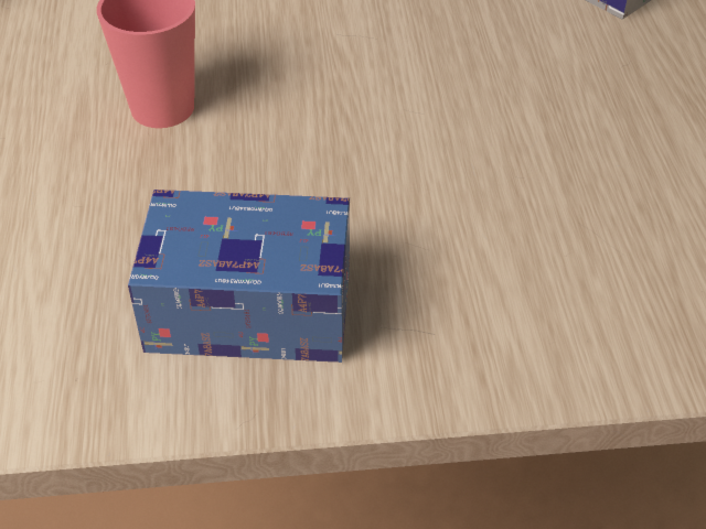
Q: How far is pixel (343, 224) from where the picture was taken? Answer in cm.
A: The range from the camera to pixel (343, 224) is 59.7 centimeters.
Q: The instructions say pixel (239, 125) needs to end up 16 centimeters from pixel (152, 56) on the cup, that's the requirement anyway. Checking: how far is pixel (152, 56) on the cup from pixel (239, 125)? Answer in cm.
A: The Euclidean distance from pixel (152, 56) on the cup to pixel (239, 125) measures 8.6 centimeters.
